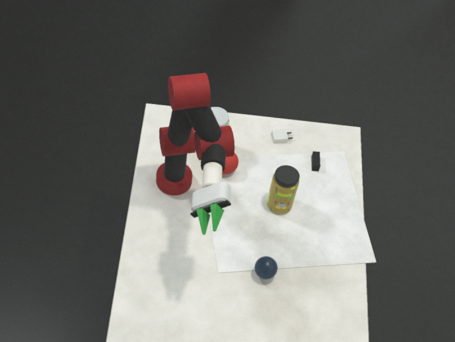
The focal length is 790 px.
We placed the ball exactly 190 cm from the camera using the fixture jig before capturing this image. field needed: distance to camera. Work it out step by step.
Depth: about 190.0 cm (given)
There's nothing to calculate: the depth is 190.0 cm.
